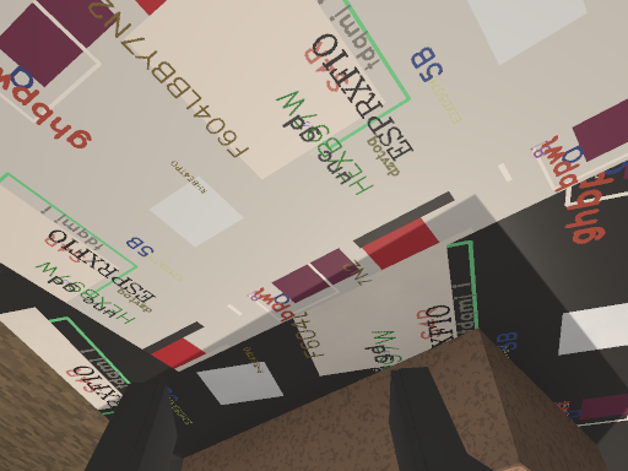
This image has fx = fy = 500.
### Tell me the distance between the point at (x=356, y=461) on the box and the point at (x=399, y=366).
around 0.061 meters

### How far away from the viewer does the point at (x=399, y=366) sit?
around 0.312 meters

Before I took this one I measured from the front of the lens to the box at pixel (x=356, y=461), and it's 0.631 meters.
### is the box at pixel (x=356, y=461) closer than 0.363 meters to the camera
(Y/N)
N

